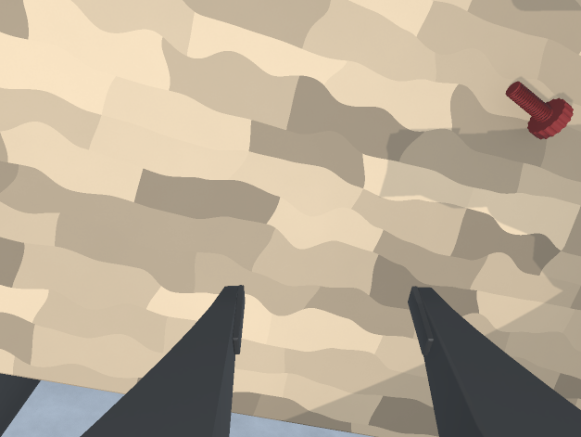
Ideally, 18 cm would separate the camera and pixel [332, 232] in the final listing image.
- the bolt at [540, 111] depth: 20 cm
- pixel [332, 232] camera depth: 21.3 cm
